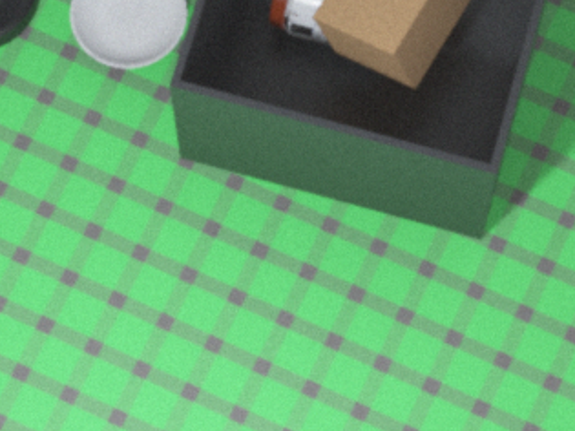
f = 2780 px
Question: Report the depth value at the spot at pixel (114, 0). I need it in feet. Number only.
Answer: 8.9

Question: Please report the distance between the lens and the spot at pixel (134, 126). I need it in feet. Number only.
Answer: 8.8

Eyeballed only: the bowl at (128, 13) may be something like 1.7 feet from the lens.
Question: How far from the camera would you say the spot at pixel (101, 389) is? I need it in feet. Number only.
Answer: 8.6

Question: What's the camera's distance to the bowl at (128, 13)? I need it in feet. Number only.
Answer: 8.9

